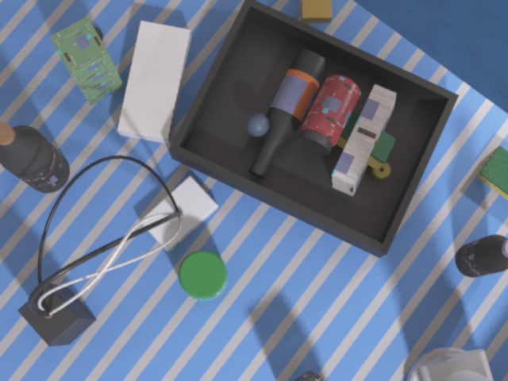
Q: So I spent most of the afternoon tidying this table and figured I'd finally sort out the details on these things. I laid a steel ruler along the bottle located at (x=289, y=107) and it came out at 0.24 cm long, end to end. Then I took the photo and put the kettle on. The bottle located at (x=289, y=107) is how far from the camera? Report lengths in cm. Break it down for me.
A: 0.24 cm can't be right, so I'll go by the picture.
Physical size ≈ 23.6 cm
Endpoints: (255, 176), (315, 53)
Apparent size = √((315 - 255)² + (176 - 53)²) = 137 px
Focal length ≈ 850 px
Distance = focal length × physical size / apparent size = 850 × 23.6 / 137 = 146.4 cm
